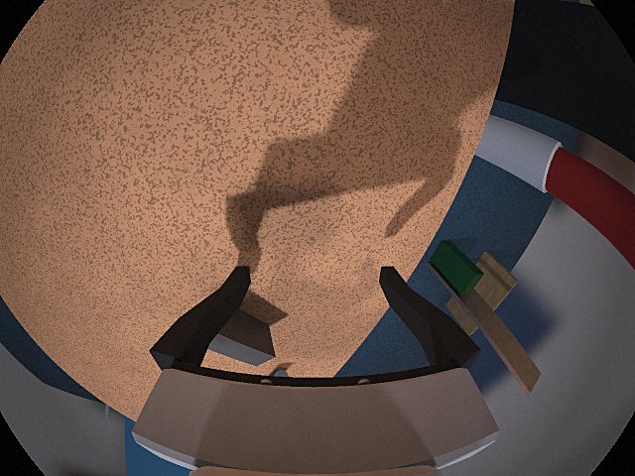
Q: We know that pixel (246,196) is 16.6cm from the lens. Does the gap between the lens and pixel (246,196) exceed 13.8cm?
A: Yes
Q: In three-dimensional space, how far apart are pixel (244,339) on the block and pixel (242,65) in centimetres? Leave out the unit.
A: 23.8
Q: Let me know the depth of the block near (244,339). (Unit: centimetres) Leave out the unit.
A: 20.7
